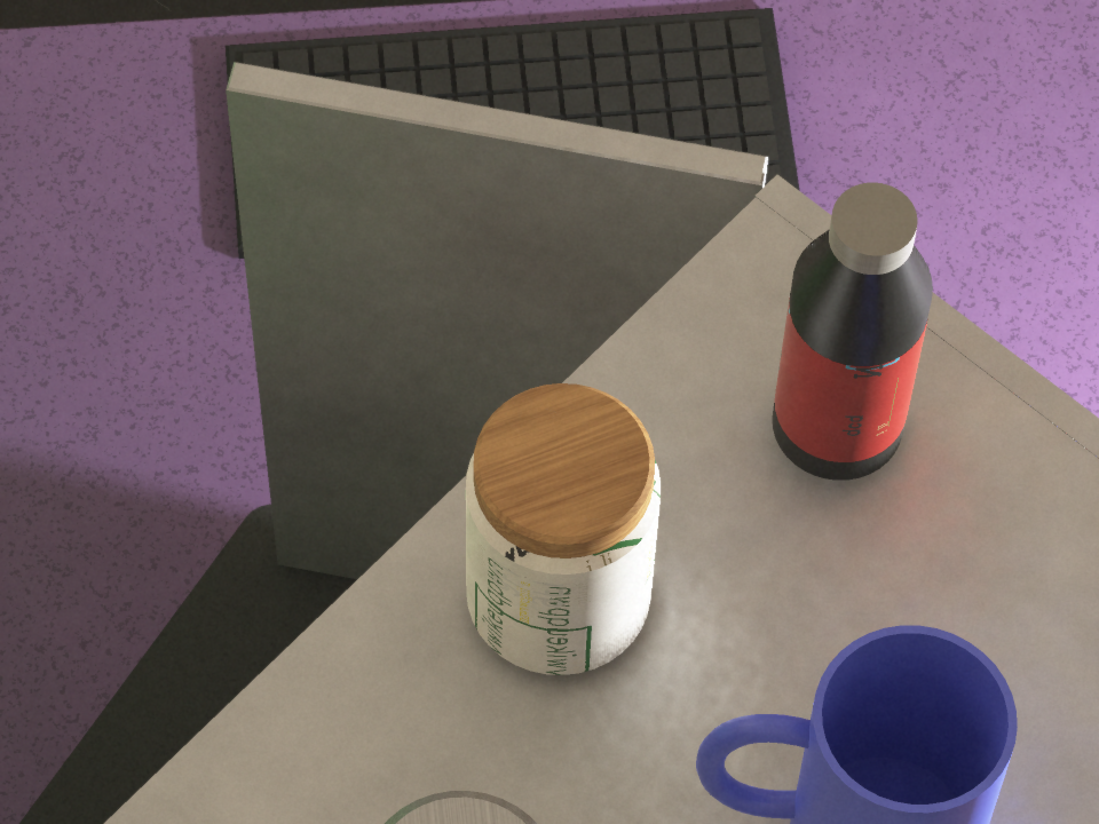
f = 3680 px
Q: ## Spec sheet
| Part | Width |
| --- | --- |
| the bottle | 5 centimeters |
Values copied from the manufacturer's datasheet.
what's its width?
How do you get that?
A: Real span = 5.0 cm (given)
No estimate is needed, so the answer is 5.0 cm.
